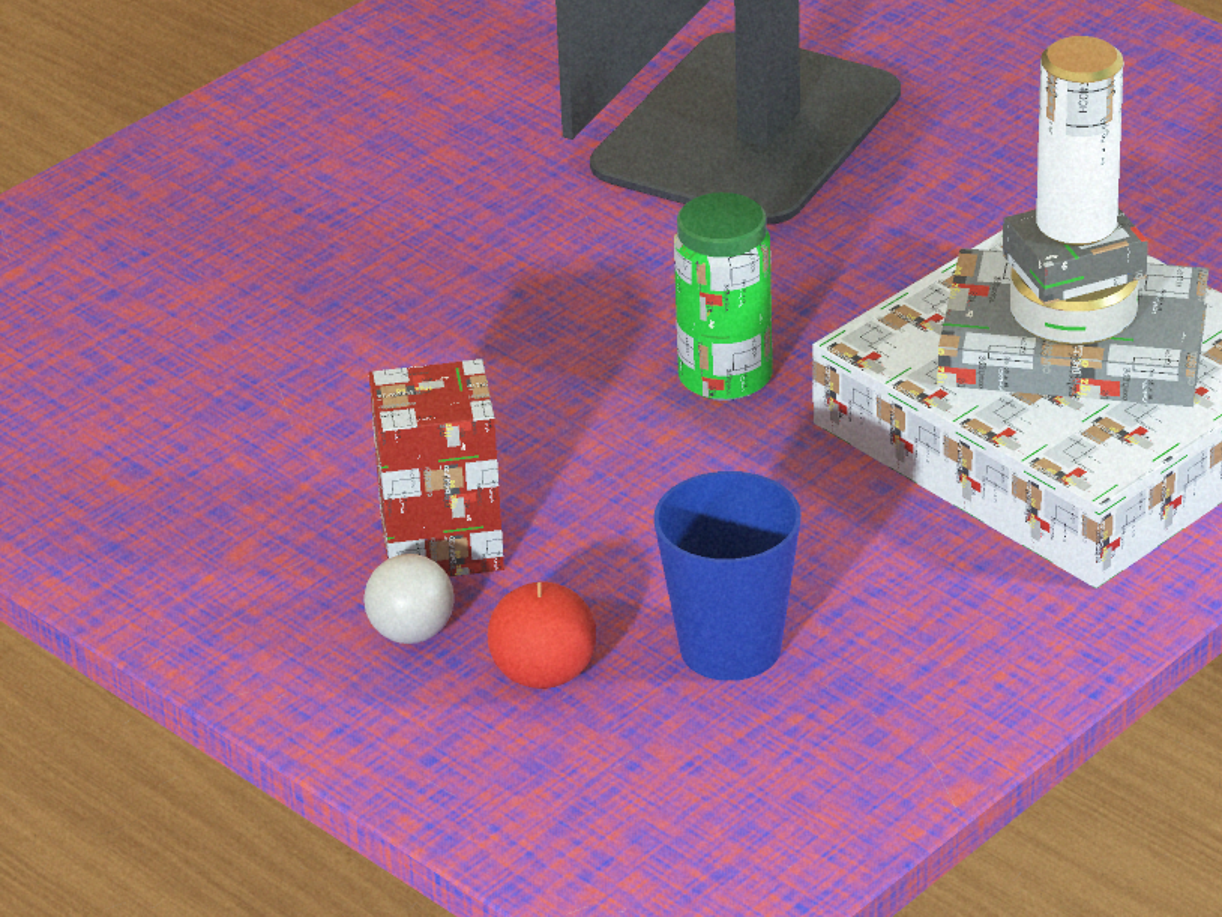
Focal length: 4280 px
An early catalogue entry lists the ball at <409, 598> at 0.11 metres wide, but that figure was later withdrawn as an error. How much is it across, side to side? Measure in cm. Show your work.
Distance ≈ 269.8 cm
Edges: (377, 629), (440, 567)
Apparent span = √((440 - 377)² + (629 - 567)²) = 88 px
Actual span = distance · apparent span / focal length = 269.8 · 88 / 4280 = 5.5 cm
